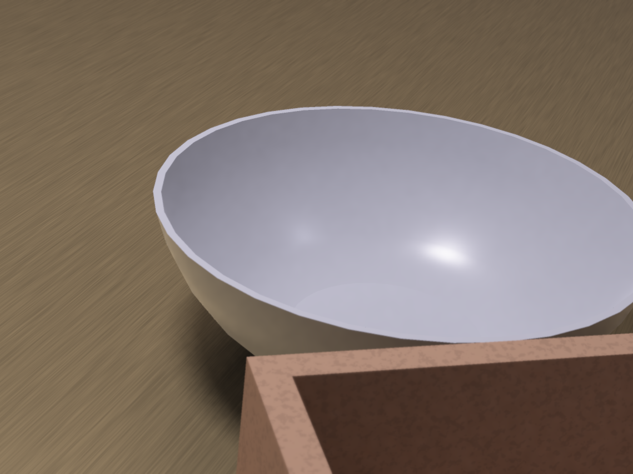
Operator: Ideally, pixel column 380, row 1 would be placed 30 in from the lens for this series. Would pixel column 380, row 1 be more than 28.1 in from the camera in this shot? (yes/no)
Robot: Yes.
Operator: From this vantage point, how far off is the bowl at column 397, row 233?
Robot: Roughly 21.5 in.
